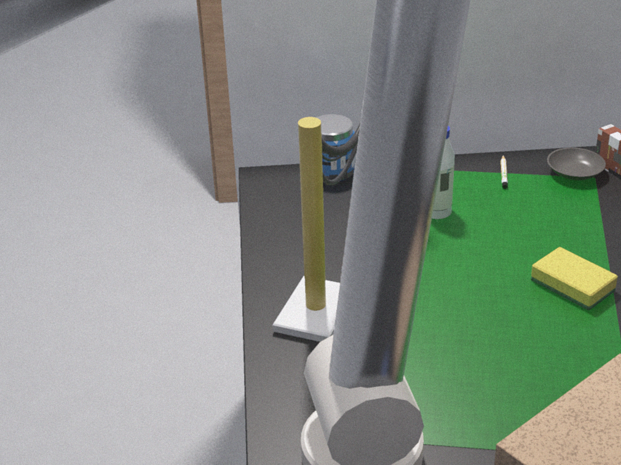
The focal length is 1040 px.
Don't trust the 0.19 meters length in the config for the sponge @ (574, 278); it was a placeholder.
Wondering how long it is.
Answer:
Approx. 0.11 meters
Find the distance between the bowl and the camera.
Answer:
Approx. 1.77 meters
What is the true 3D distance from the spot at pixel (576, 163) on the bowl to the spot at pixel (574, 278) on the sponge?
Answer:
Approx. 0.37 meters
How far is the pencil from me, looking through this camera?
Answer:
Approx. 1.74 meters
